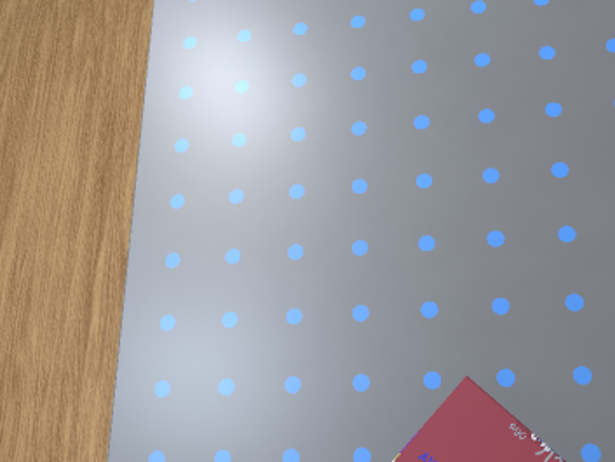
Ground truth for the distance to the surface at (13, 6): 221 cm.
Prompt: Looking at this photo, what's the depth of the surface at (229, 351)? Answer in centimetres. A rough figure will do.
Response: 66 cm

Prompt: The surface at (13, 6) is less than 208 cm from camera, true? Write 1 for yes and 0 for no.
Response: 0

